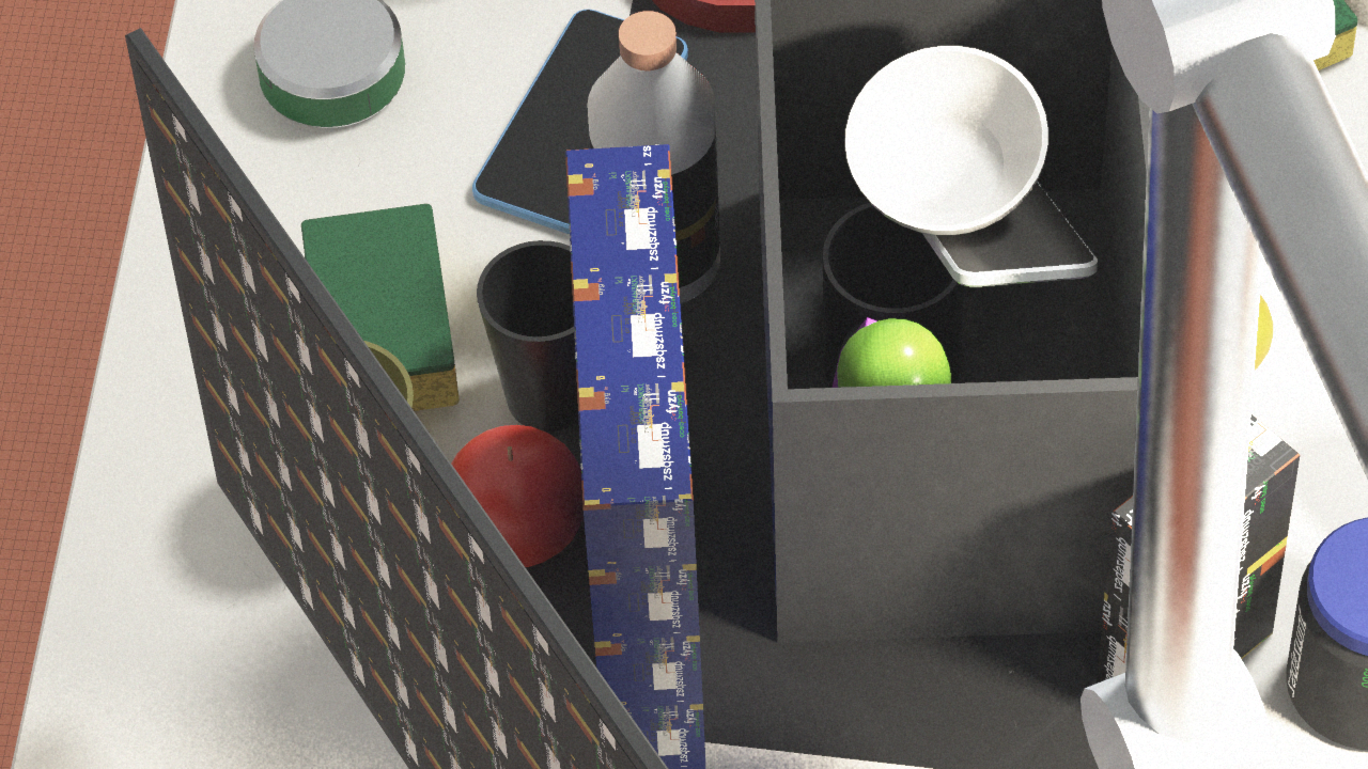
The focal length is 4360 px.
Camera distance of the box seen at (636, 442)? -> About 2.04 metres.
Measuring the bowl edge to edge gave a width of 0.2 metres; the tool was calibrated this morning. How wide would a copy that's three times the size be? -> It works out to 0.6 metres.
